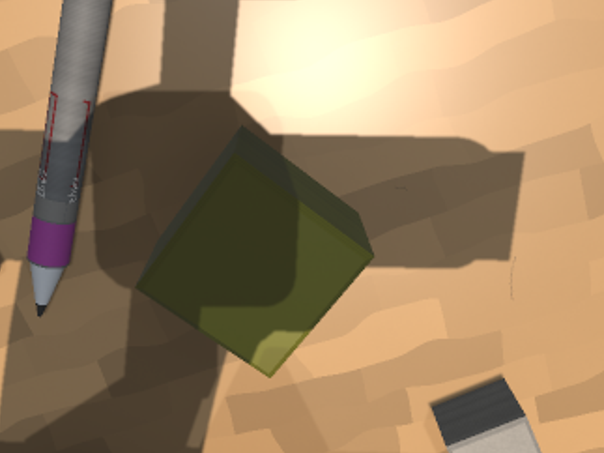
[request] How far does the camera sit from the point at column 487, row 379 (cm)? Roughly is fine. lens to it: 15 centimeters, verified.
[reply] 15 centimeters.
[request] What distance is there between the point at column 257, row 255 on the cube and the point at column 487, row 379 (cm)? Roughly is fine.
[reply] 6 centimeters.
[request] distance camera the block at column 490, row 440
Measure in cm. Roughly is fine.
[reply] 14 centimeters.
